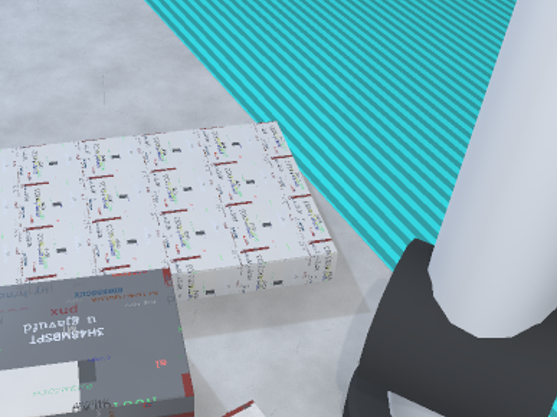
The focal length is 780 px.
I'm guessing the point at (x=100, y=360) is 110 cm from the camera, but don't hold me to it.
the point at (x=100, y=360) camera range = 44.8 cm
